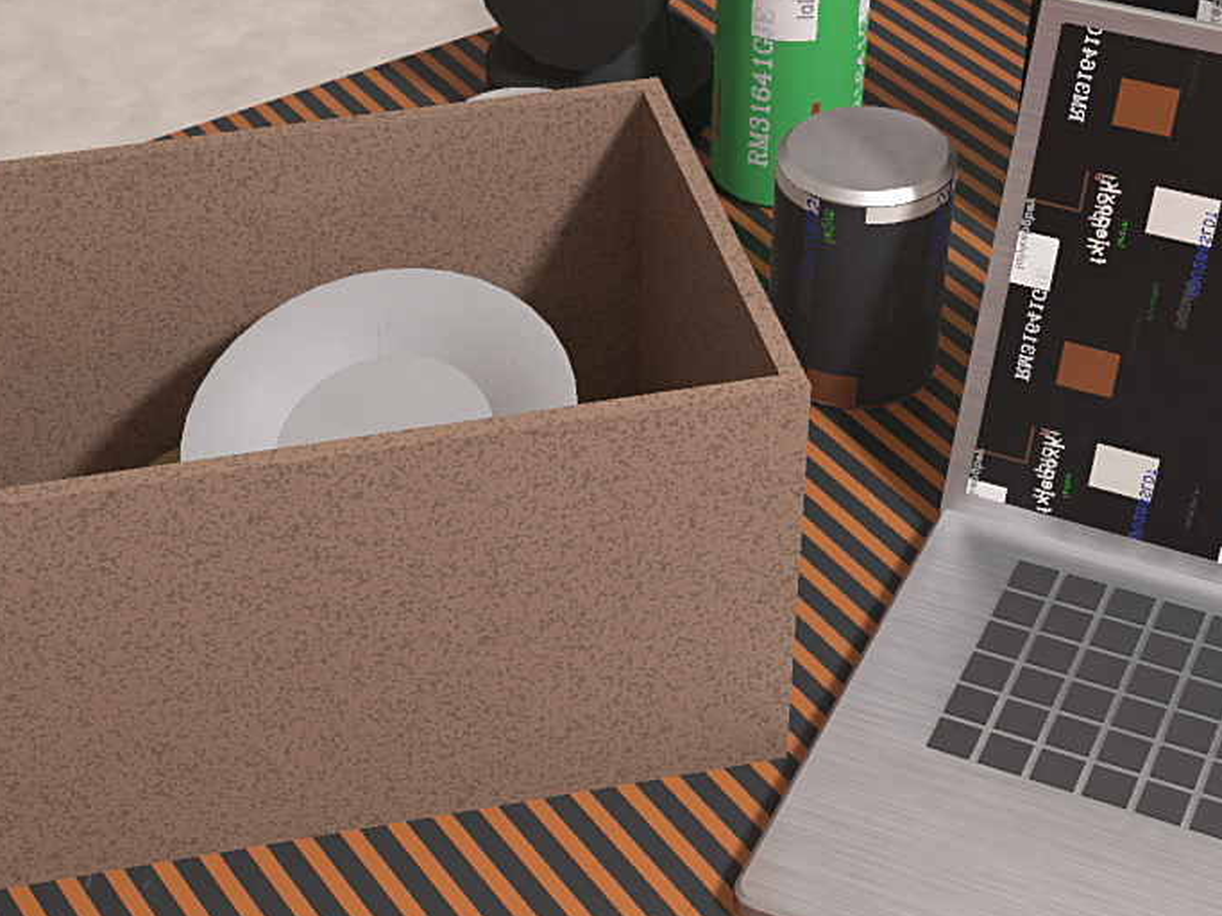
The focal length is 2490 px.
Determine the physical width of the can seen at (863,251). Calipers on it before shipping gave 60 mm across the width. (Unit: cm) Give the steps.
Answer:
True span ≈ 6.0 cm (from the question)
There's nothing to calculate: the width is 6.0 cm.
